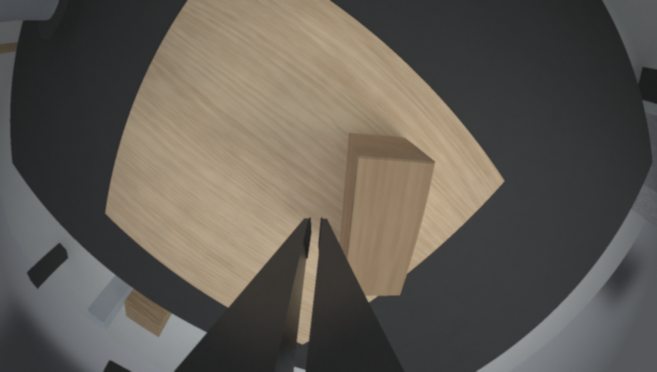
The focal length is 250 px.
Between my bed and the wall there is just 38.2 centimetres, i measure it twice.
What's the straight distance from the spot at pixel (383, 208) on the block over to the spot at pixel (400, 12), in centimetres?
13.6
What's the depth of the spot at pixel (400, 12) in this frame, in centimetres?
13.7
